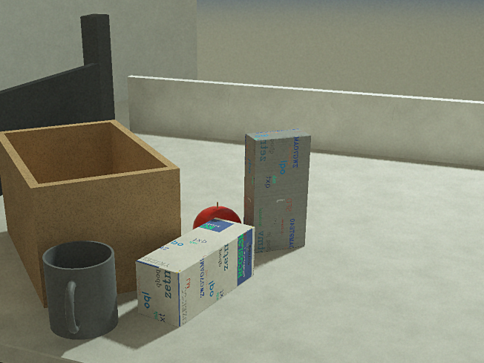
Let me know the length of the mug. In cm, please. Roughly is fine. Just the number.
13

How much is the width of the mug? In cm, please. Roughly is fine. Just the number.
8

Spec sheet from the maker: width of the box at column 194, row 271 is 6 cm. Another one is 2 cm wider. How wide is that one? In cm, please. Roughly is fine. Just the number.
8

